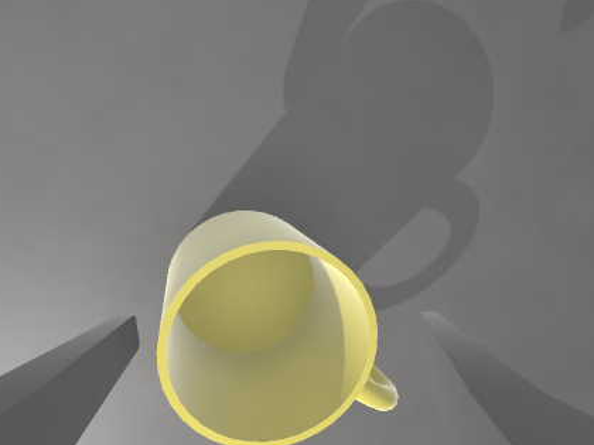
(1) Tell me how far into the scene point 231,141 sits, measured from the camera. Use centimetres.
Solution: About 22.1 cm
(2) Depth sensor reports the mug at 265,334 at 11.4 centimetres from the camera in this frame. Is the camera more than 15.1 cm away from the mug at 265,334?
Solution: Nope
